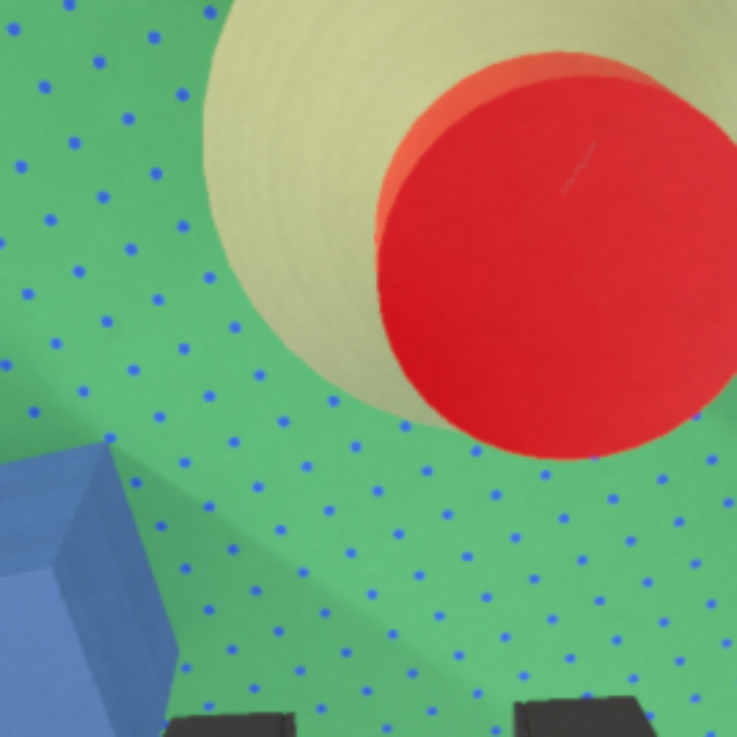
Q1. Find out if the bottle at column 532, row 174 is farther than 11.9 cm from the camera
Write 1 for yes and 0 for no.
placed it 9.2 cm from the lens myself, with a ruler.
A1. 0

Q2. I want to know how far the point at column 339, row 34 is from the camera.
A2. 11.8 cm

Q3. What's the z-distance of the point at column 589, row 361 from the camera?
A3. 9.7 cm

